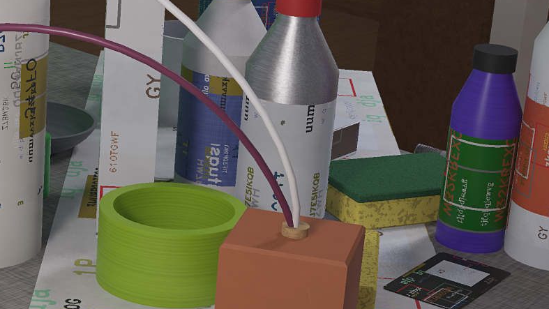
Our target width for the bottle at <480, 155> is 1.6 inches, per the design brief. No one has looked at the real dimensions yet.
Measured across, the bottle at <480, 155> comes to 1.9 inches.
